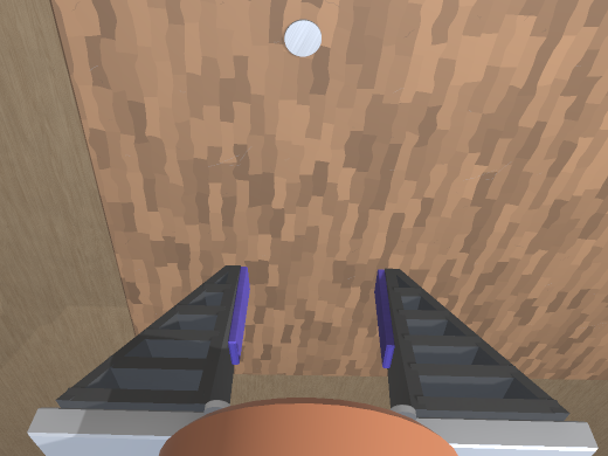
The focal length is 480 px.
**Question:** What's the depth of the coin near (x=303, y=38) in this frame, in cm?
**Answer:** The depth is 30.3cm.

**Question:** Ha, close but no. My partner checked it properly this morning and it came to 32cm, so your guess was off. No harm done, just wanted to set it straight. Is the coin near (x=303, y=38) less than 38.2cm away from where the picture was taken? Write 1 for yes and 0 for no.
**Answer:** 1

